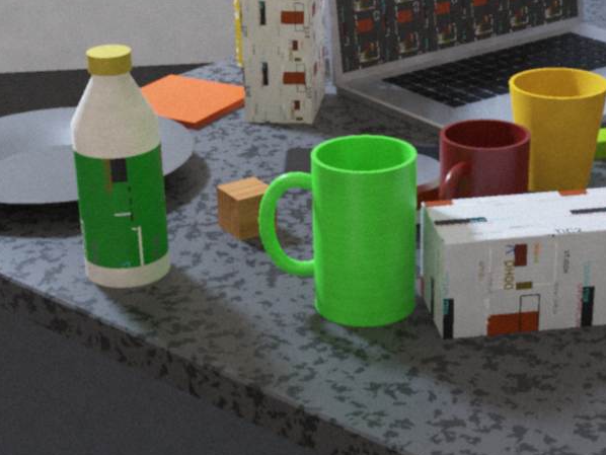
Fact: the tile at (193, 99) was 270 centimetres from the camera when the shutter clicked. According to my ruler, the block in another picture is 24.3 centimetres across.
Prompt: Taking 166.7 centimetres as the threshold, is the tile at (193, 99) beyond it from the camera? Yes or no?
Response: yes

